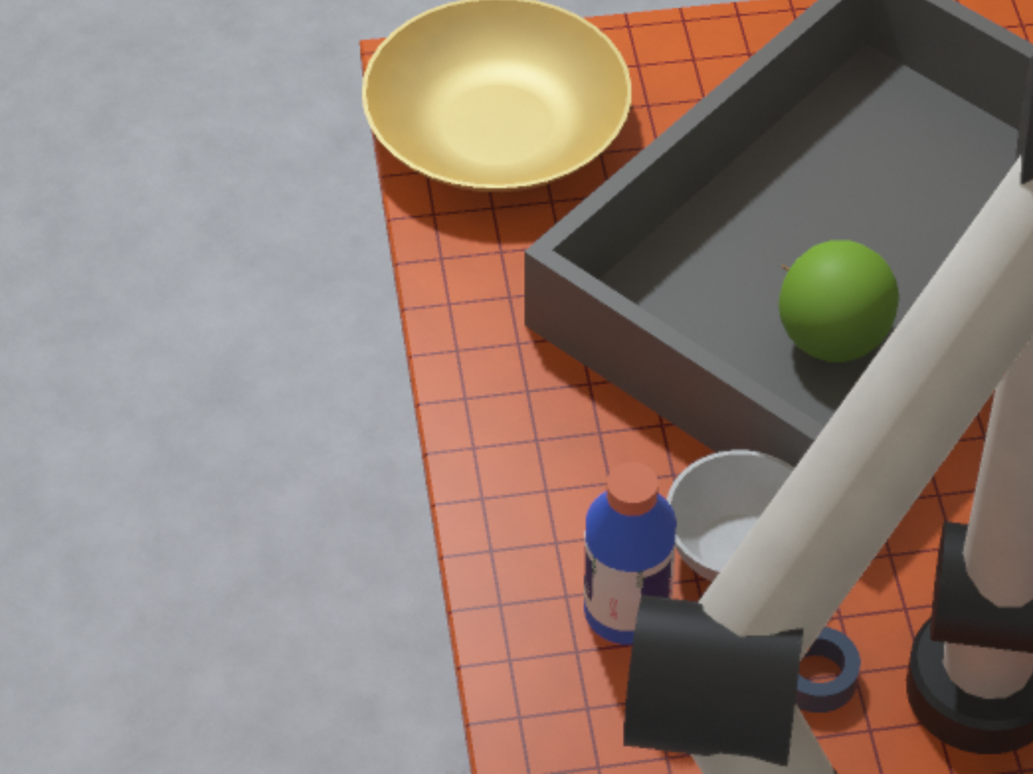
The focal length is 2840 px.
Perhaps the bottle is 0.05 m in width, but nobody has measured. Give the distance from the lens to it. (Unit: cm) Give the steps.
True span ≈ 5.3 cm
Edge pixels: (584, 550), (673, 555)
Span in pixels = √((673 - 584)² + (555 - 550)²) = 89 px
Distance = focal length · true span / span in pixels = 2840 · 5.3 / 89 = 169.1 cm
